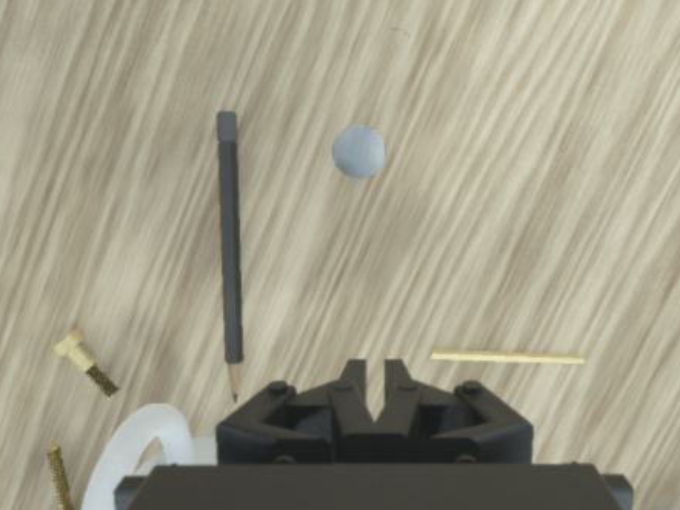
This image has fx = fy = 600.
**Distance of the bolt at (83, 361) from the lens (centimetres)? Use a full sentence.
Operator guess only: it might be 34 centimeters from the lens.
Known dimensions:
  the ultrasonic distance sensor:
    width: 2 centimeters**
Seen from the camera, the bolt at (83, 361) lies at a depth of 23.9 centimeters.

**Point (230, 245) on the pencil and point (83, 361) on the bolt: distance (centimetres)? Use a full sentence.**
Measured point to point, point (230, 245) on the pencil and point (83, 361) on the bolt are 7.1 centimeters apart.

